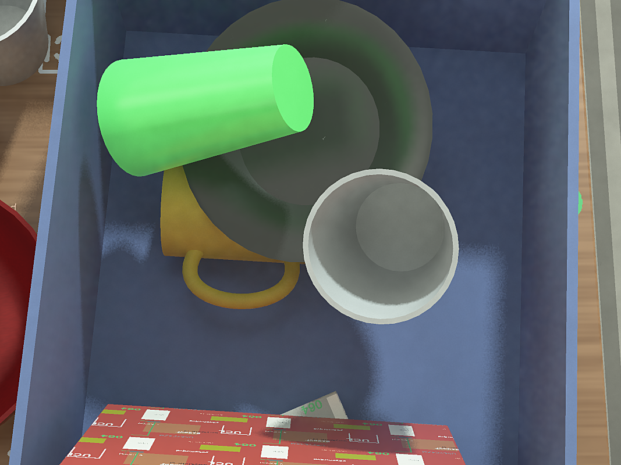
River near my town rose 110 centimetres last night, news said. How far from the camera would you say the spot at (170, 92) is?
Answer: 75.1 centimetres
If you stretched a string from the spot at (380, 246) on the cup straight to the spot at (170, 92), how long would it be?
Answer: 15.6 centimetres
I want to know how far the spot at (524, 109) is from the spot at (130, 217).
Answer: 28.7 centimetres
